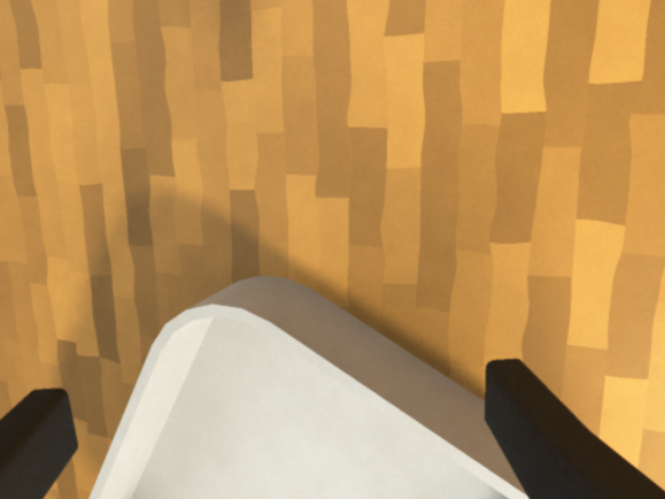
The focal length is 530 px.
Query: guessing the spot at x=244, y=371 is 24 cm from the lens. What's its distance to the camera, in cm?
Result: Approximately 23.5 cm.
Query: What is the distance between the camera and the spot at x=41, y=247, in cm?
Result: Approximately 26.5 cm.
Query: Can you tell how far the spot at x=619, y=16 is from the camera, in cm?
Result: Approximately 16.1 cm.
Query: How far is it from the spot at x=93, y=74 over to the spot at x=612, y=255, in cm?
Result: Approximately 21.8 cm.
